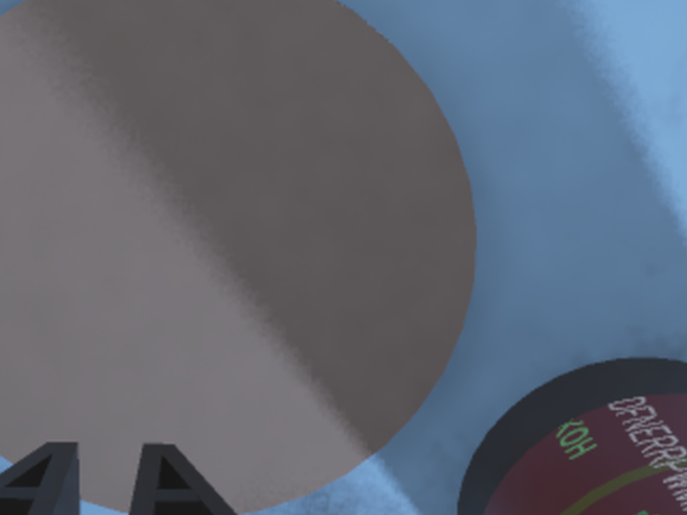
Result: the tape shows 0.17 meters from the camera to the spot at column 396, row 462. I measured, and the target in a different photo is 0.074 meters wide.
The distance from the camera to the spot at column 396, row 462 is 0.17 meters.
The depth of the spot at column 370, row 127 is 0.151 meters.
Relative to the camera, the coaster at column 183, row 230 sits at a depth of 0.153 meters.
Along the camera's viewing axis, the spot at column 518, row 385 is 0.168 meters out.
